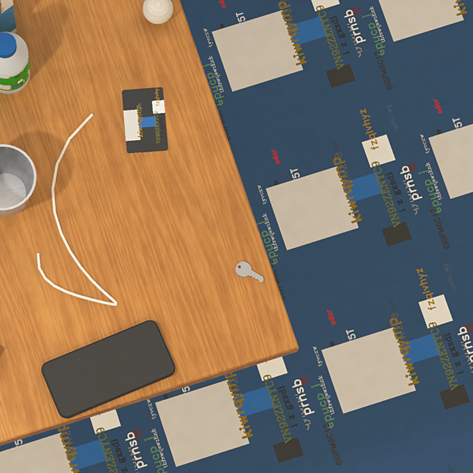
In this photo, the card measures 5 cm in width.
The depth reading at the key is 299 cm.
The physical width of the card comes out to 5 cm.
